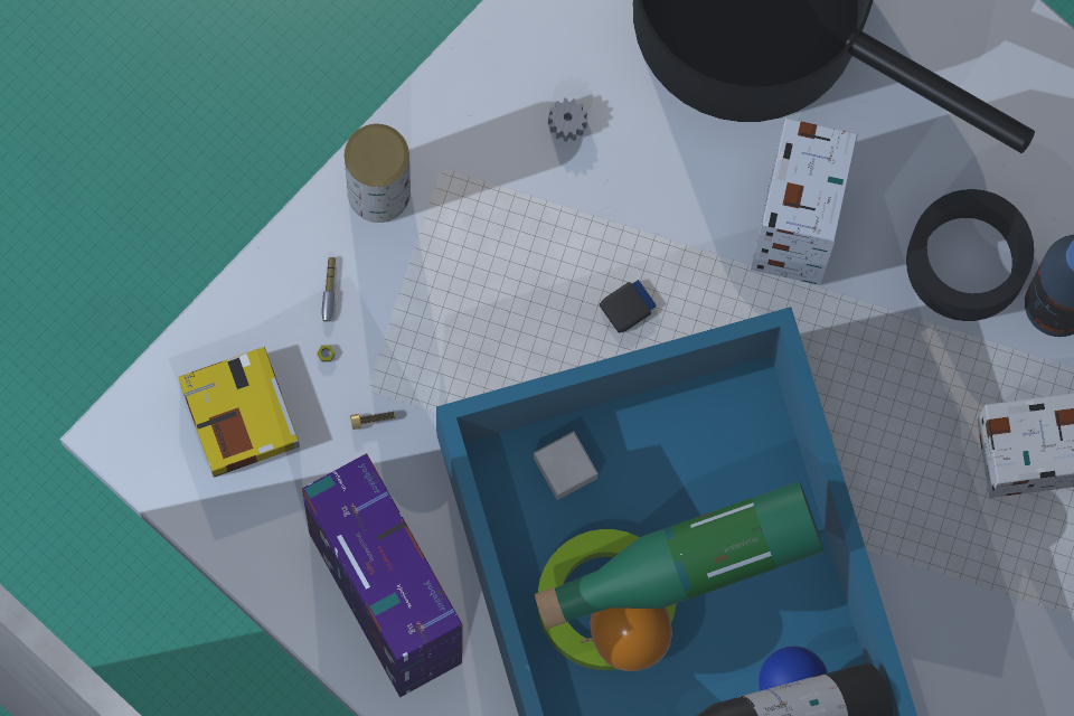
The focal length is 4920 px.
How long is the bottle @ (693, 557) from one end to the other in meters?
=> 0.23
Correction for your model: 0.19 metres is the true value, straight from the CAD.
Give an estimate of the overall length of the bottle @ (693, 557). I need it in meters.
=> 0.19
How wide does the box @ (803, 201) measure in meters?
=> 0.05
